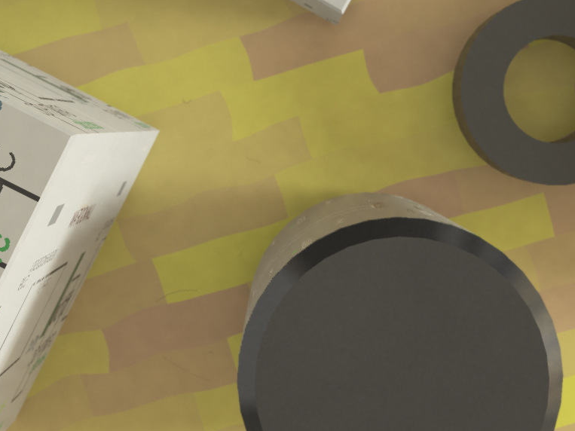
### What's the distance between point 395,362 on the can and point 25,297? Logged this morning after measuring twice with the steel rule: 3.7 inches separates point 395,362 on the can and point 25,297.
3.7 inches.

